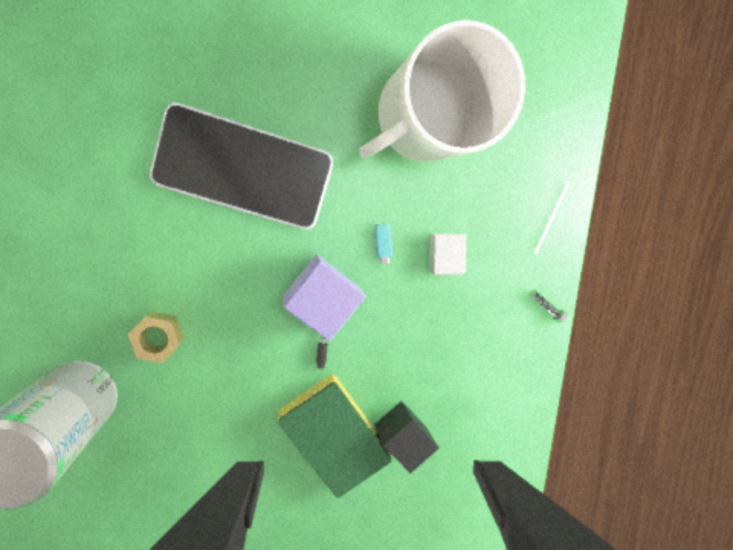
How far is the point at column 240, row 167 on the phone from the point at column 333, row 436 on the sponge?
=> ~262 mm
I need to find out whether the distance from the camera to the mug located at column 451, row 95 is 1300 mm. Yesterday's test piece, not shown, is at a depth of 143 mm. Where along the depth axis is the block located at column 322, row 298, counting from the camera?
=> It's about 381 mm away.
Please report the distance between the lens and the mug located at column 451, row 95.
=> Approximately 419 mm.
